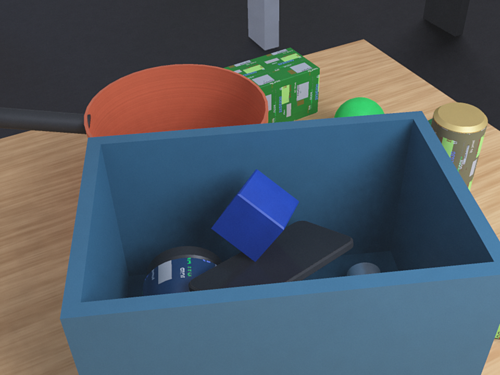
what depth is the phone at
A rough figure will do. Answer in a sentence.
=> Relative to the camera, the phone sits at a depth of 54 cm.
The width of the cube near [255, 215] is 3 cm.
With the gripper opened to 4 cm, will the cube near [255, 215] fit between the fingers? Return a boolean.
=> true
